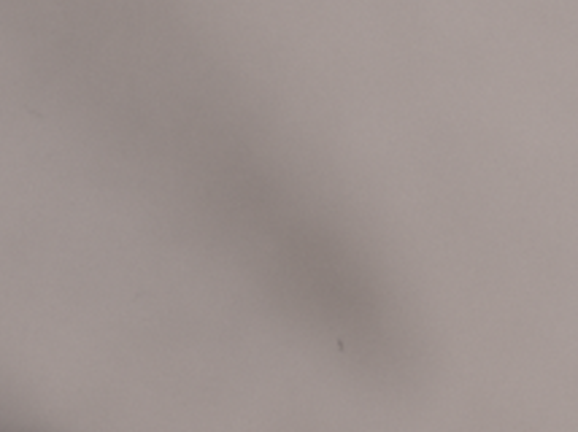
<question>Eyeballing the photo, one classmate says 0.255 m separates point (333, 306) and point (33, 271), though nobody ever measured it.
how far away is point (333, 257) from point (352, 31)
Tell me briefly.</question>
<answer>Approximately 0.03 m.</answer>
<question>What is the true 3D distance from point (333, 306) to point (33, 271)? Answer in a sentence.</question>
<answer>That's roughly 0.04 m.</answer>
